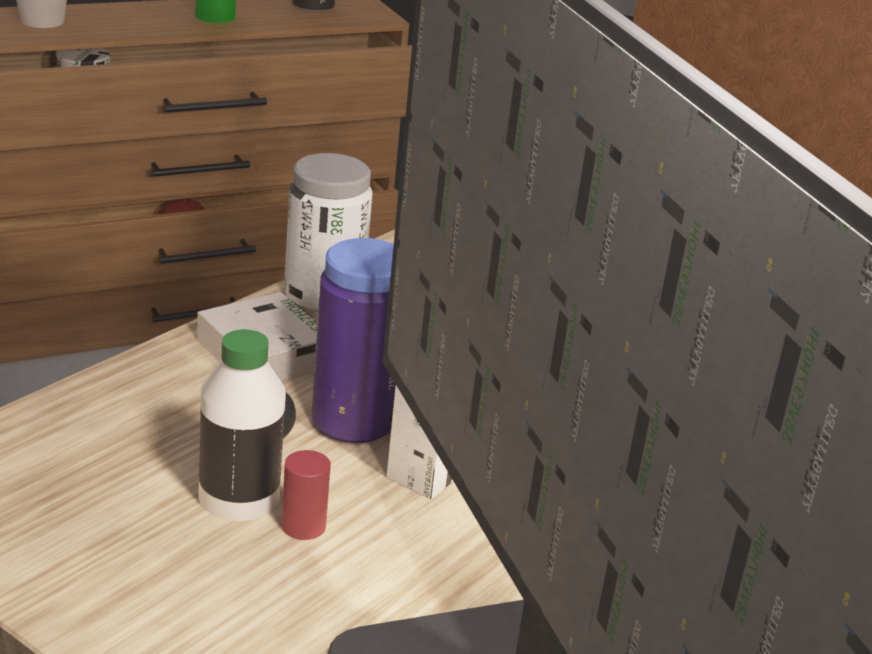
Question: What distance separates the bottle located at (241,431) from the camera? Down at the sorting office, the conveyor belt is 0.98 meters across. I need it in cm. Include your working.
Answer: Real size ≈ 5.4 cm
Edge pixels: (200, 423), (283, 426)
Apparent size = √((283 - 200)² + (426 - 423)²) = 83 px
Focal length ≈ 1450 px
Distance = focal length × real size / apparent size = 1450 × 5.4 / 83 = 94.3 cm
